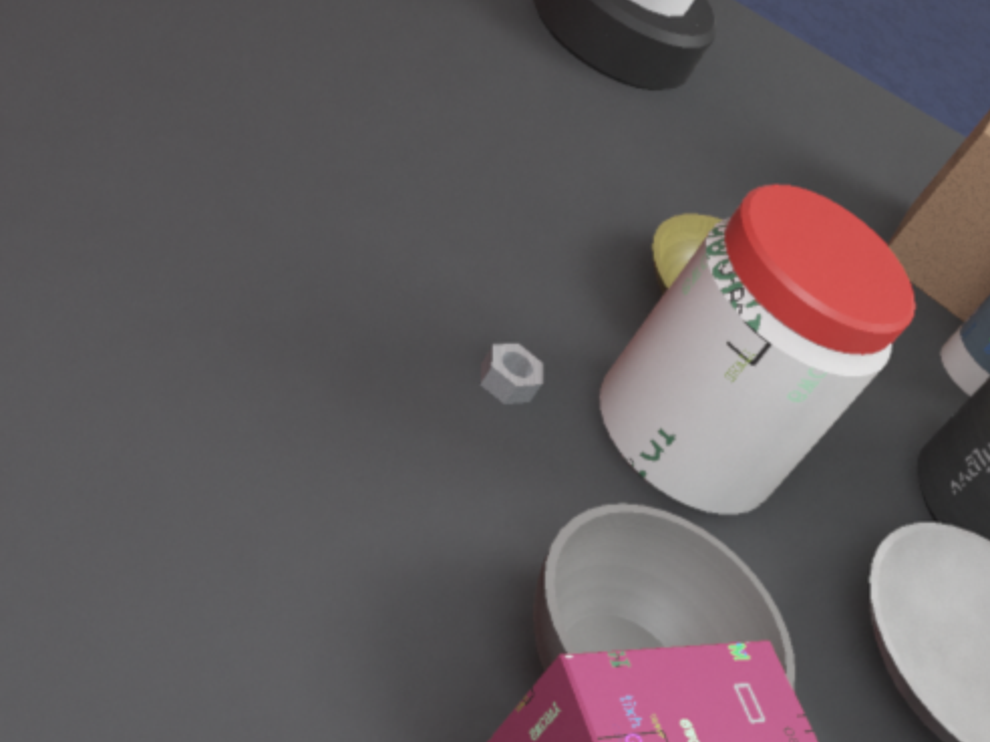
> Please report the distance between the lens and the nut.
About 20.7 inches.
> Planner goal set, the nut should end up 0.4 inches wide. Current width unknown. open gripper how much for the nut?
About 0.8 inches.
